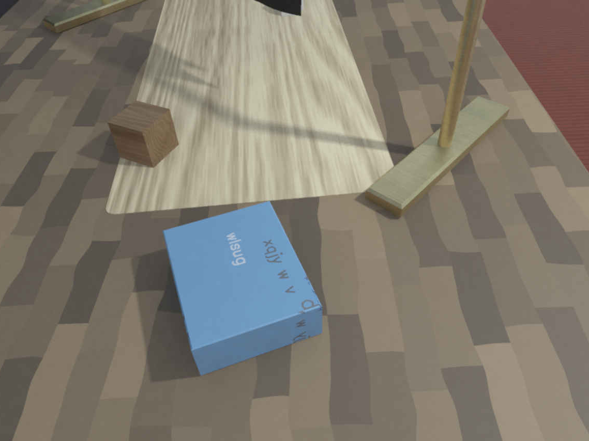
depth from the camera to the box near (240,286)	25.8 cm
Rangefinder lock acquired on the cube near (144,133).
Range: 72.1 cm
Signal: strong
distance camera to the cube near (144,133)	72.1 cm
